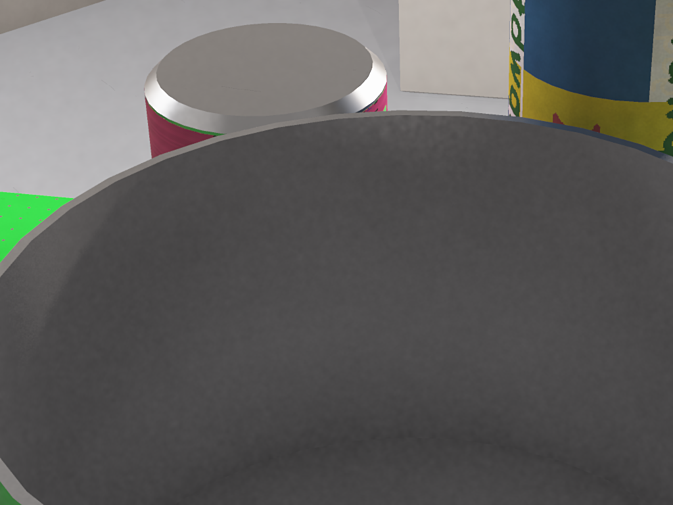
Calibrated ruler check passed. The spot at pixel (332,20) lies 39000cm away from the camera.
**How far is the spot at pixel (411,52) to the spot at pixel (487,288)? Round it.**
234cm

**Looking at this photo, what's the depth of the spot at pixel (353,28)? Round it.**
307cm

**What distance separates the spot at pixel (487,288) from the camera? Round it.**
48cm

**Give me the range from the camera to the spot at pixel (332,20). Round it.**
Roughly 311cm. The 39000cm figure must have the wrong number or unit.

